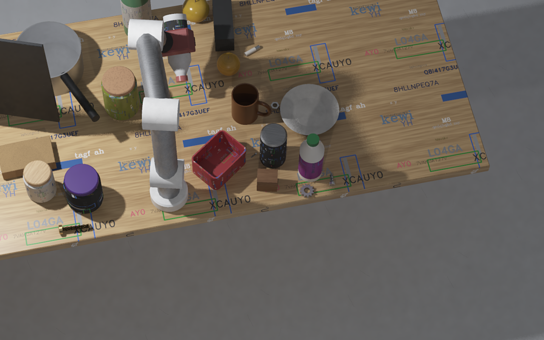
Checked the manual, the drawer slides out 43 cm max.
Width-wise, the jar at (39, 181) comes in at 7 cm.
